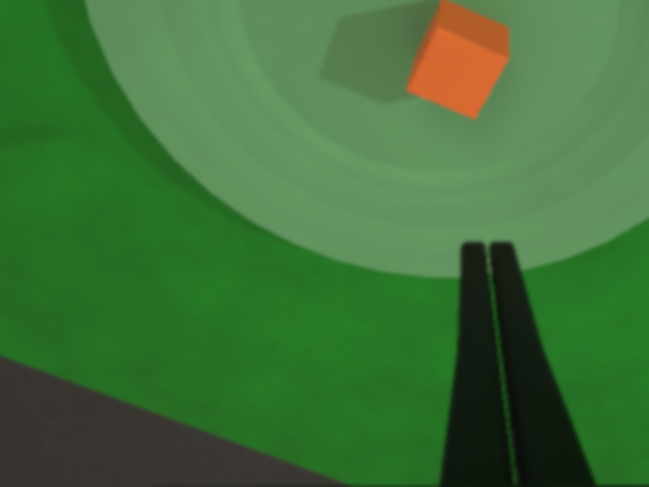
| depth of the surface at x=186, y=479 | 2.422 m |
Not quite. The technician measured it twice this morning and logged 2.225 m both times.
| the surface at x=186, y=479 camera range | 2.225 m |
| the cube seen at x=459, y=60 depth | 0.185 m |
